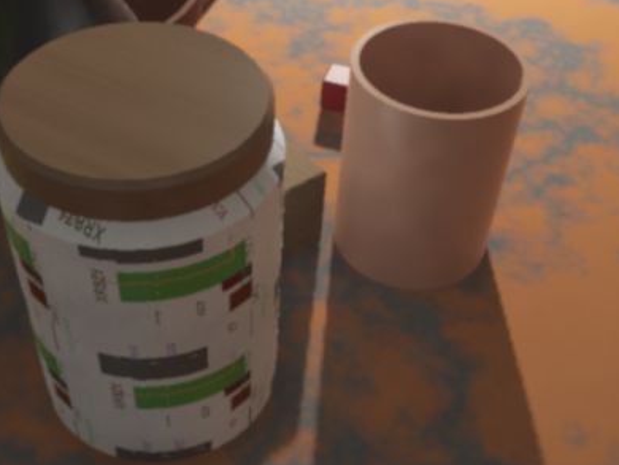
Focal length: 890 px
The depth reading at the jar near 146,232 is 24 centimetres.
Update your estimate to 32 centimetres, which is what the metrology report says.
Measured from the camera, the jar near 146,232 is 32 centimetres away.
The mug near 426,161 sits 45 centimetres from the camera.
